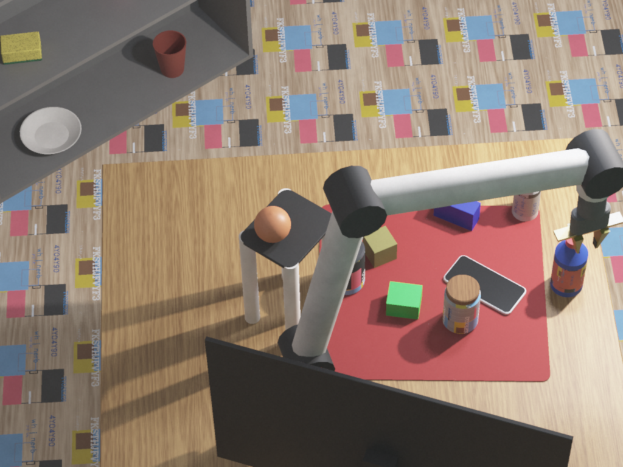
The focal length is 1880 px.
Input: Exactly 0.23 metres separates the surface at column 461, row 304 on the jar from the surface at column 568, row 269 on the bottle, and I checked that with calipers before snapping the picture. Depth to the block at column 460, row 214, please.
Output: 3.79 metres.
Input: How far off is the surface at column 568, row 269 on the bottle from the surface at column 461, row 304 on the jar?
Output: 0.23 metres.
